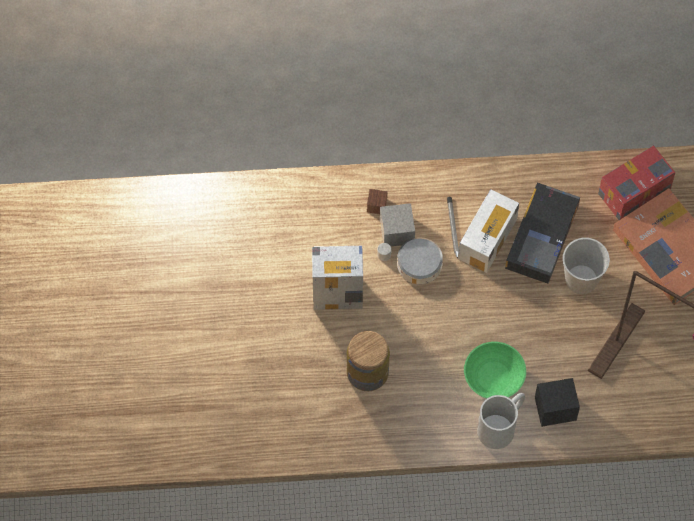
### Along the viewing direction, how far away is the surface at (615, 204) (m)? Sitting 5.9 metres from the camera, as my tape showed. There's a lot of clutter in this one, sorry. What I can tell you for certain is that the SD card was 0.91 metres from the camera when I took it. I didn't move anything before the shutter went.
5.9 metres

